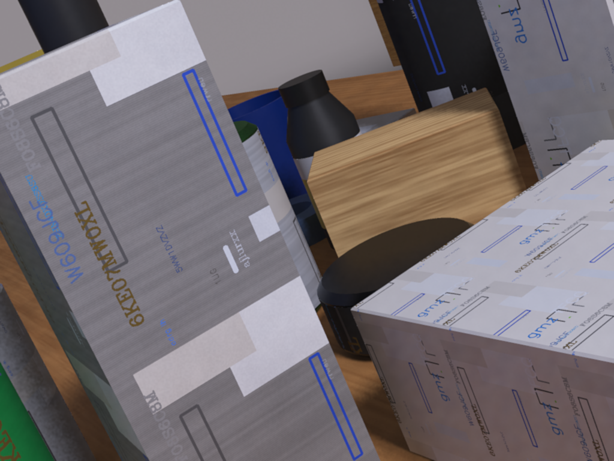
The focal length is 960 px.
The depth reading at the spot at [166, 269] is 29.7 cm.
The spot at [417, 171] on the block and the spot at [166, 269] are 25.3 cm apart.
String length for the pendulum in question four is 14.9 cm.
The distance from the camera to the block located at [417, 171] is 52.3 cm.
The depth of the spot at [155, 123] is 29.1 cm.
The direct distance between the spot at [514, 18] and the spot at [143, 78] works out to 23.7 cm.
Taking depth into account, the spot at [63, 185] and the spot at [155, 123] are 3.4 cm apart.
